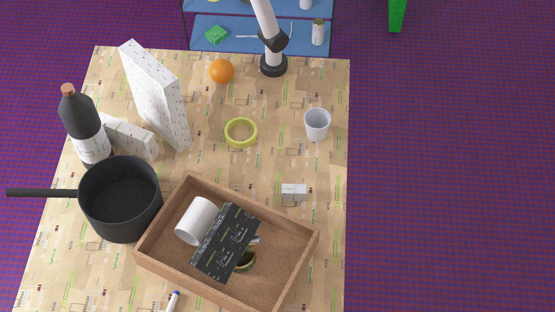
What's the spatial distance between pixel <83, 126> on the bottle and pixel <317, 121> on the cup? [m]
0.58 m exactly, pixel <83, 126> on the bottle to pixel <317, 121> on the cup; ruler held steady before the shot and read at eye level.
0.58 m.
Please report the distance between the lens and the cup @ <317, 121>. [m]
Approx. 1.67 m.
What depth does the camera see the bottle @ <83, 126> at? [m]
Approx. 1.46 m.
